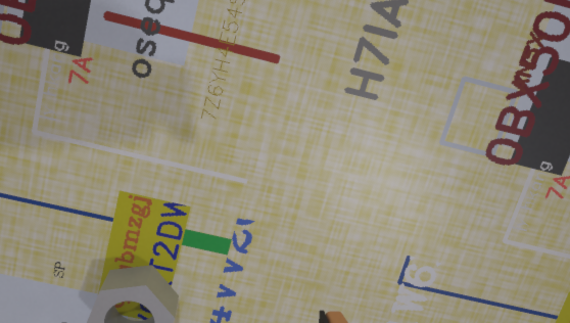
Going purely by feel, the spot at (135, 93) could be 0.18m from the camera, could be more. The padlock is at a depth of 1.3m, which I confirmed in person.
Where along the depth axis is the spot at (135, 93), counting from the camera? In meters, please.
0.211
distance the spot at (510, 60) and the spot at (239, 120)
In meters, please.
0.133
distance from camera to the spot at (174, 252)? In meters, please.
0.234
